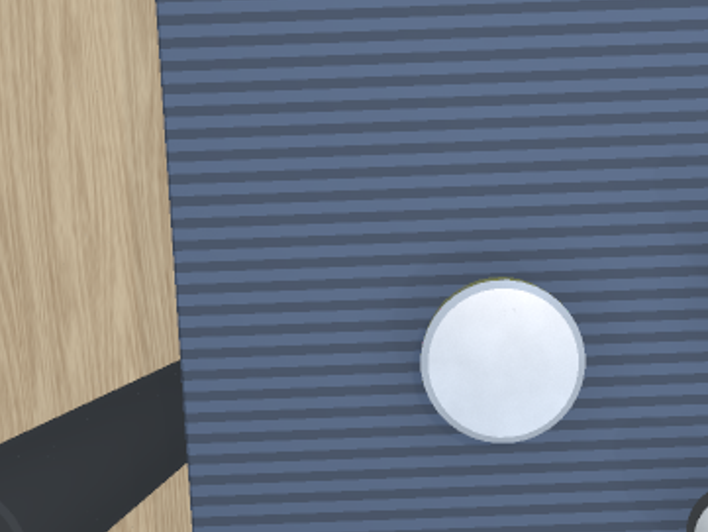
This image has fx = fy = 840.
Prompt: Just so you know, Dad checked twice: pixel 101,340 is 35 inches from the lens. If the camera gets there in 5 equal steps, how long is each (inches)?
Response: That would be 7 inches.

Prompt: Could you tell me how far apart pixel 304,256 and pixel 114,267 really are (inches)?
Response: It comes to 23 inches.

